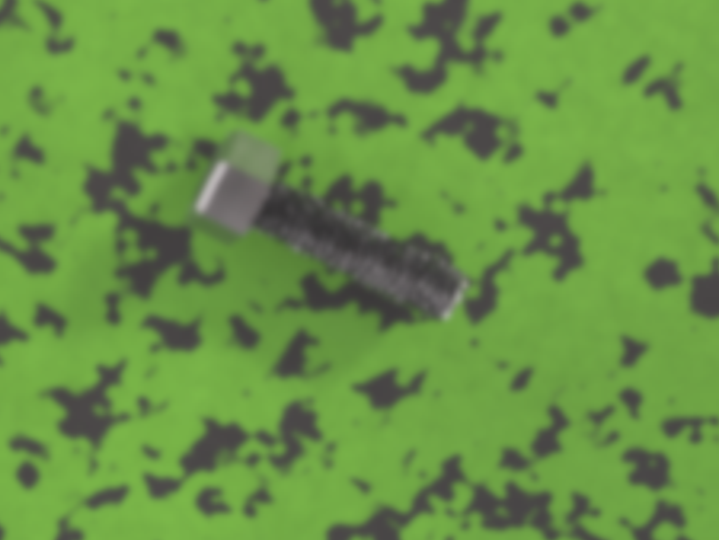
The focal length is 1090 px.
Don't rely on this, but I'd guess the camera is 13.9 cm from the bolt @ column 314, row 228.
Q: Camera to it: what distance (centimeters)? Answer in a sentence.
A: The distance between the lens and the bolt @ column 314, row 228 is 10.5 cm.
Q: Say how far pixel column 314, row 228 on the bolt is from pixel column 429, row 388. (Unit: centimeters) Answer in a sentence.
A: Going straight from pixel column 314, row 228 on the bolt to pixel column 429, row 388 covers 2.5 cm.
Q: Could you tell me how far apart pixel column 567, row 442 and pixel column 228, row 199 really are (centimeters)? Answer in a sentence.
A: The distance from pixel column 567, row 442 to pixel column 228, row 199 is 4.9 cm.
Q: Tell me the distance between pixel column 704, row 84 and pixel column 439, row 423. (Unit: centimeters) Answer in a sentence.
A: Pixel column 704, row 84 and pixel column 439, row 423 are 4.4 cm apart.
